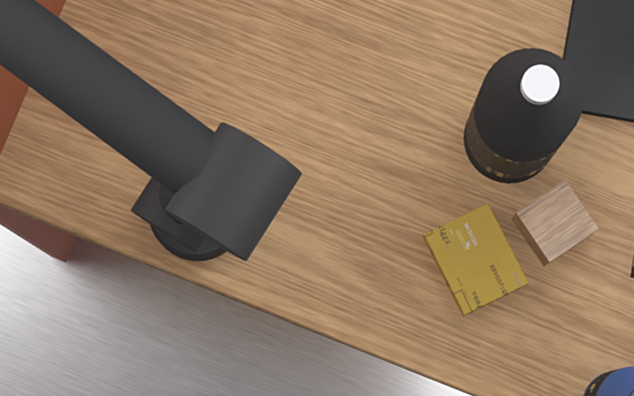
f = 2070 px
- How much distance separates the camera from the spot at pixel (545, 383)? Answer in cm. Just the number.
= 196
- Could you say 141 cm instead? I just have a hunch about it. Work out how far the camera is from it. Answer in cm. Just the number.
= 196
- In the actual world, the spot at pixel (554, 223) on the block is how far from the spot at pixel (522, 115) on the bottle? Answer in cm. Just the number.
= 23
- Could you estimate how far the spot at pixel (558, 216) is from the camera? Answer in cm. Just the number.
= 192
